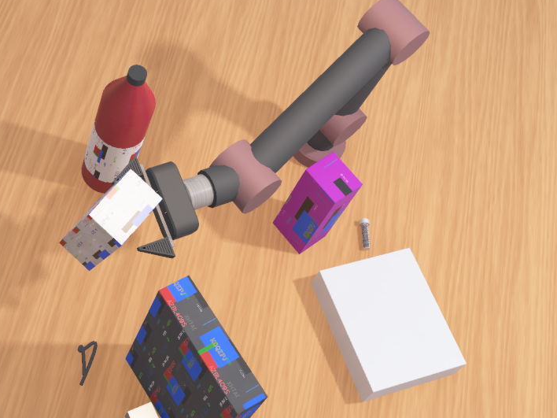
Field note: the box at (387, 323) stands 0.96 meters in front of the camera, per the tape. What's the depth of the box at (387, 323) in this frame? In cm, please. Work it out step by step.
Distance from the camera ≈ 96.0 cm (from the question)
No estimate is needed, so the answer is 96.0 cm.
